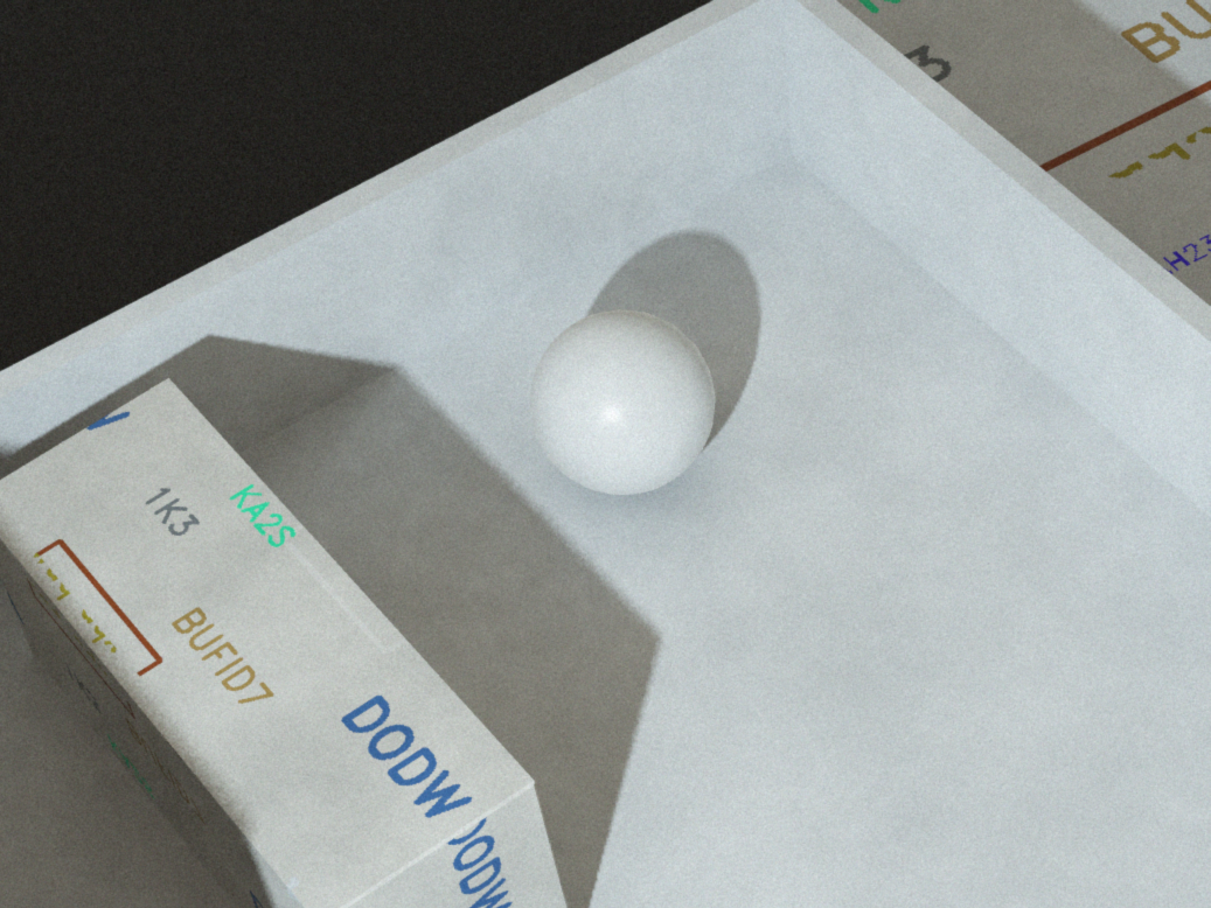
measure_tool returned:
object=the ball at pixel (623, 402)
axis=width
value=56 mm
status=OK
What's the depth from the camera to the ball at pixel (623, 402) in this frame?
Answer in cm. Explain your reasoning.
Actual span ≈ 5.6 cm (your figure)
Edge pixels: (557, 336), (687, 467)
Span in the image = √((687 - 557)² + (467 - 336)²) = 185 px
Focal length ≈ 3940 px
Depth = focal length · actual span / span in the image = 3940 · 5.6 / 185 = 119.3 cm
